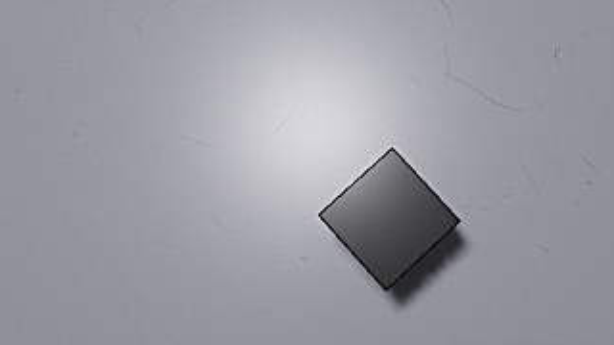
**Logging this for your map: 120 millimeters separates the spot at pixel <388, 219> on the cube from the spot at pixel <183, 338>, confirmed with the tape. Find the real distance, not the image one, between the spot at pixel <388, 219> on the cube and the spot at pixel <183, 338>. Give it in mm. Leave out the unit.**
120

